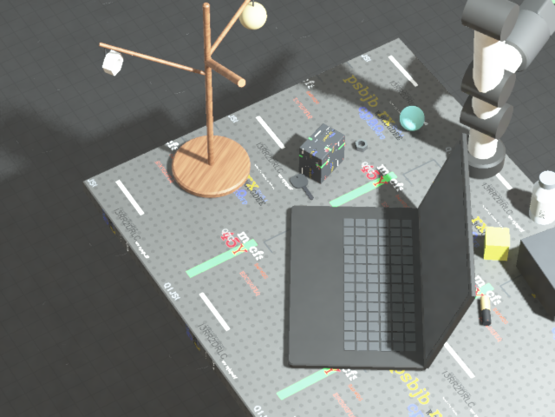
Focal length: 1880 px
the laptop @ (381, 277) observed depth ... 3.01 m.
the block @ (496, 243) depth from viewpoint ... 3.03 m.
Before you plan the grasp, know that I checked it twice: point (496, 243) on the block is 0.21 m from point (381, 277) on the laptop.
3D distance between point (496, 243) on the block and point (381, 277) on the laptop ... 0.21 m.
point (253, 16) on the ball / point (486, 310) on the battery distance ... 0.66 m.
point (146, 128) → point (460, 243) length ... 1.77 m.
